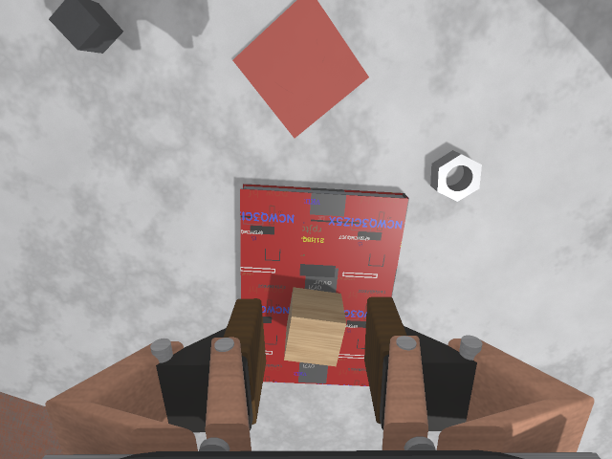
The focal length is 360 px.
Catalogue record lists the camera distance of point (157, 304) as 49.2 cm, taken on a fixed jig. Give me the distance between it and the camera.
49.2 cm.

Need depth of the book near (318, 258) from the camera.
Roughly 44.2 cm.

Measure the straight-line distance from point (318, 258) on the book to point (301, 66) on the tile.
Roughly 21.5 cm.

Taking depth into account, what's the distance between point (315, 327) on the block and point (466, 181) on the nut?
Roughly 23.9 cm.

